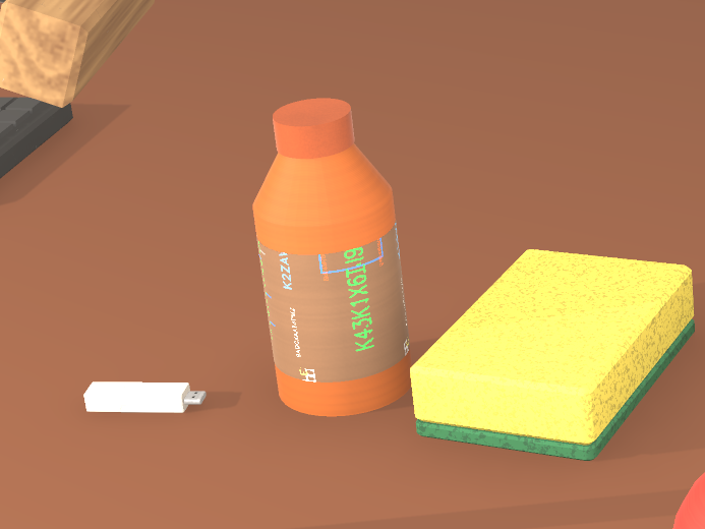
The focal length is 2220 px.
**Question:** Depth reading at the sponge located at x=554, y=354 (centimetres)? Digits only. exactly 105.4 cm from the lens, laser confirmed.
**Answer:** 105.4

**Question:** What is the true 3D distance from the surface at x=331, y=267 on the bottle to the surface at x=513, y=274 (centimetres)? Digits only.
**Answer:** 11.9

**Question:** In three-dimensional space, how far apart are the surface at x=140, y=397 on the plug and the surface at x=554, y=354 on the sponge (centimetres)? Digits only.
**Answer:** 21.7

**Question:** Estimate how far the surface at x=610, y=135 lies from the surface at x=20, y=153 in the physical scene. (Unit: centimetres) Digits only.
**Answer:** 39.2

